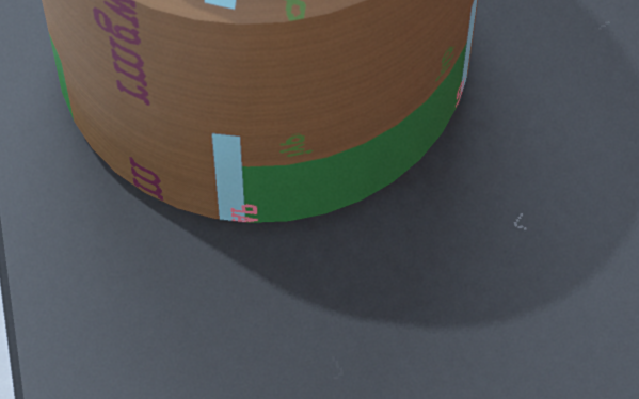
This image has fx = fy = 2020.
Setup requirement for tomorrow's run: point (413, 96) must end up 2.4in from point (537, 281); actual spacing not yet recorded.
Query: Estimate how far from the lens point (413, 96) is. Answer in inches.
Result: It's 15in away.
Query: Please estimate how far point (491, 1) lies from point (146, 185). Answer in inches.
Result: Straight line: 3.4in.
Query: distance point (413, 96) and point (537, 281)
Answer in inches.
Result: Roughly 1.9in in a straight line.
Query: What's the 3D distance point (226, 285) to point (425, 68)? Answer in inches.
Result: About 2.5in apart.
